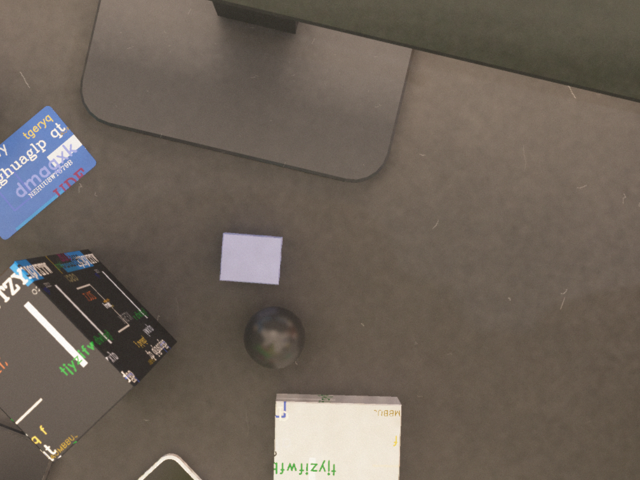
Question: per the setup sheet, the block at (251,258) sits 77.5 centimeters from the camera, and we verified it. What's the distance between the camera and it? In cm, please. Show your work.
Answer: Depth = 77.5 cm, as given
Answer: 77.5 cm
